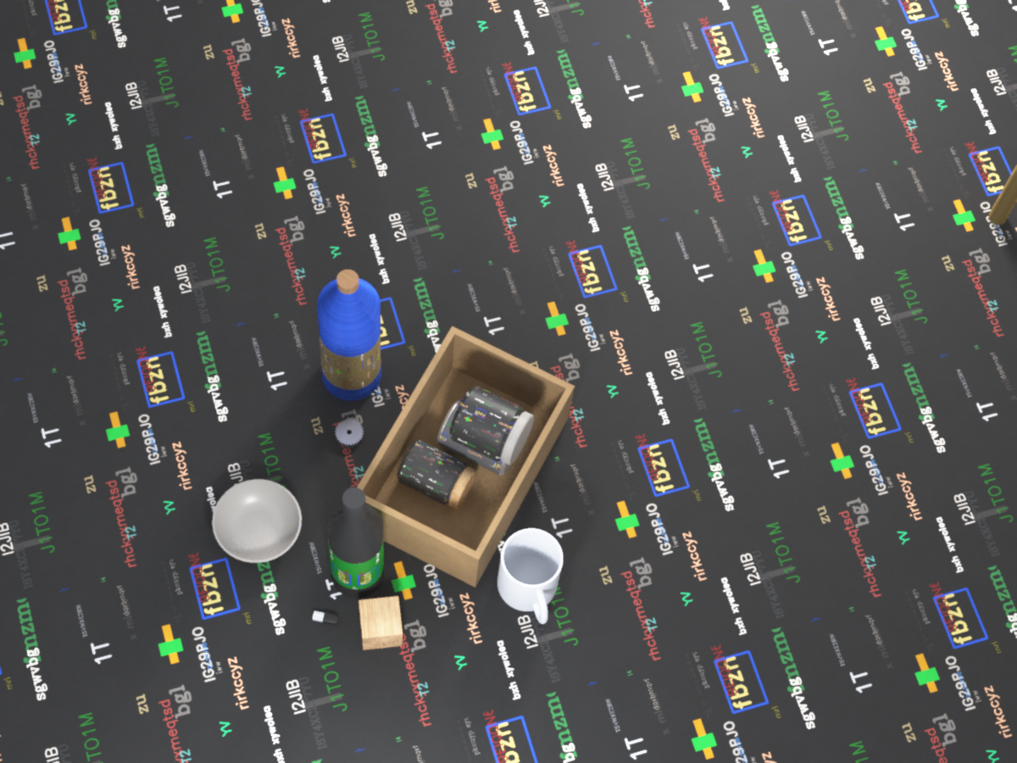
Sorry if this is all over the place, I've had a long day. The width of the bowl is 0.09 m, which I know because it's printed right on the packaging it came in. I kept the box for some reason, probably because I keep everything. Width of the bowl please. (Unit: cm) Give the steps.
Physical size ~ 9.0 cm (from the question)
So the width is 9.0 cm.
